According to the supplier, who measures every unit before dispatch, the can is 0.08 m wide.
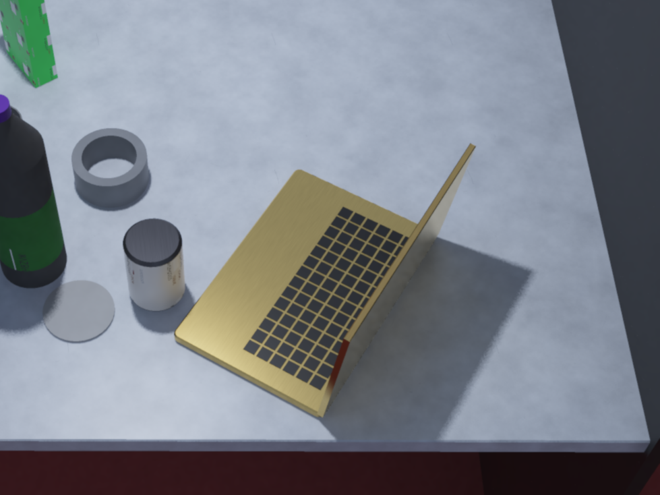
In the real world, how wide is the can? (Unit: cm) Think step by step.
Actual span = 8.0 cm (your figure)
Answer: 8.0 cm
